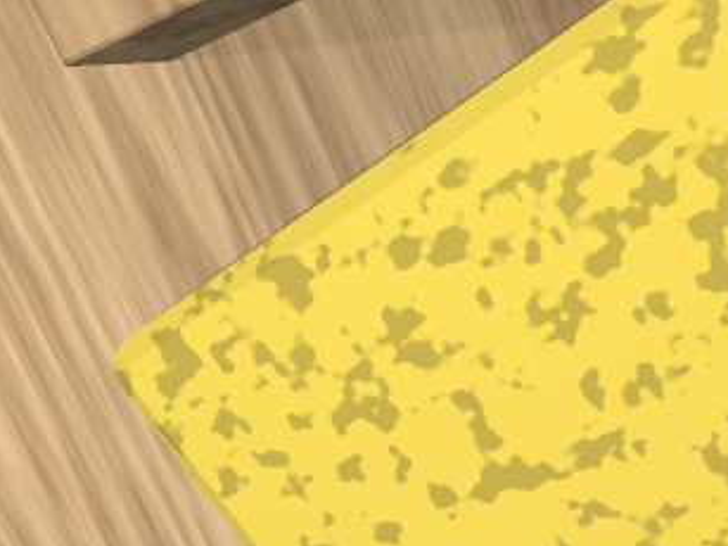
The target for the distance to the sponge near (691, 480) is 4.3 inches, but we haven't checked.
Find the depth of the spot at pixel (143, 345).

3.7 inches

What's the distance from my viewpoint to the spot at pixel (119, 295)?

5 inches

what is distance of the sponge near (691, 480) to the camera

3.5 inches

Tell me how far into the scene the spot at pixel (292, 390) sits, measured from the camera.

3.6 inches

